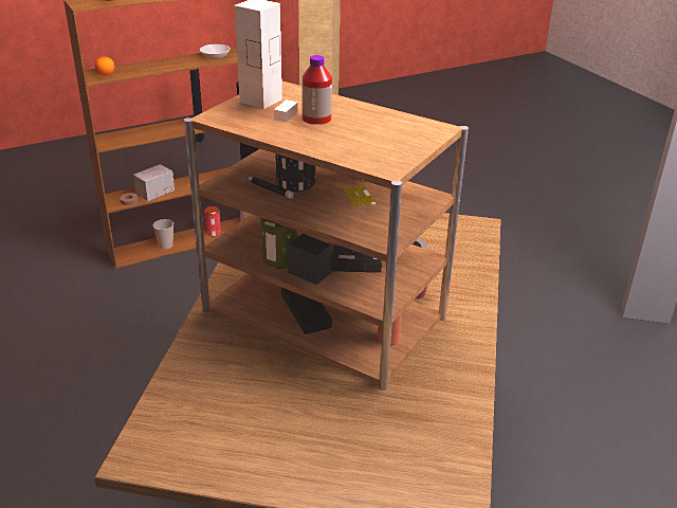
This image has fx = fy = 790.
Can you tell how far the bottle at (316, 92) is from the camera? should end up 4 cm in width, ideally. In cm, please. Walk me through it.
Actual size ≈ 6.2 cm
Endpoints: (302, 89), (331, 89)
Size in the image = 331 - 302 = 29 px
Depth = focal length · actual size / size in the image = 790 · 6.2 / 29 = 168.9 cm
